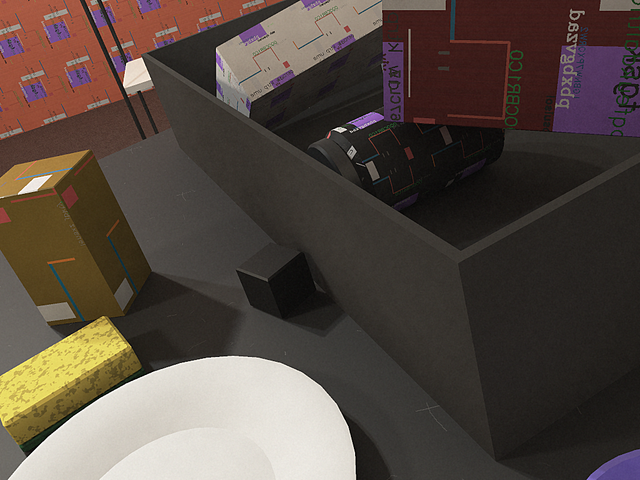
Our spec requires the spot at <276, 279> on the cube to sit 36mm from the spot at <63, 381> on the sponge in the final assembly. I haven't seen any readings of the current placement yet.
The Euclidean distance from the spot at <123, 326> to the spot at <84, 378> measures 88mm.
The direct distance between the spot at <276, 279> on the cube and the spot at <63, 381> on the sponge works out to 150mm.
